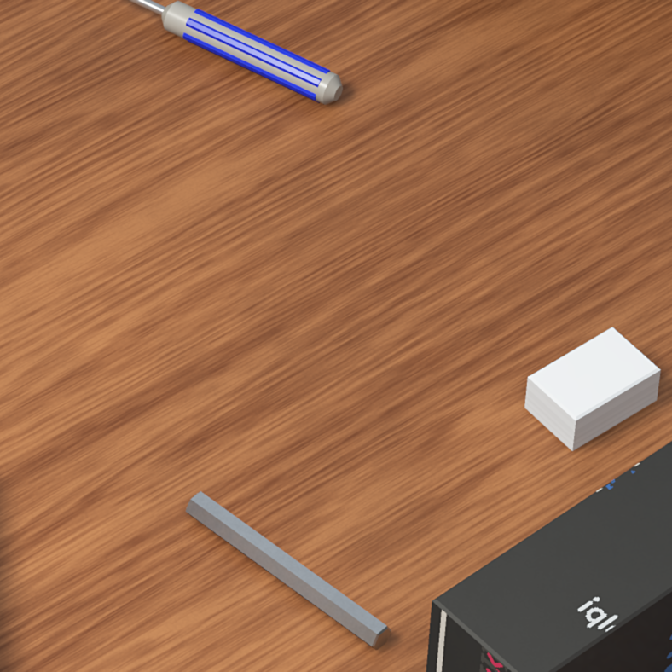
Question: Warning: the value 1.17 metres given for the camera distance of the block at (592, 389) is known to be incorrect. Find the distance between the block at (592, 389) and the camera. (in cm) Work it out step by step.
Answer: Real size ≈ 2.5 cm
Edge pixels: (570, 352), (614, 425)
Apparent size = √((614 − 570)² + (425 − 352)²) = 85 px
Focal length ≈ 4720 px
Distance = focal length × real size ÷ apparent size = 4720 × 2.5 ÷ 85 = 138.8 cm
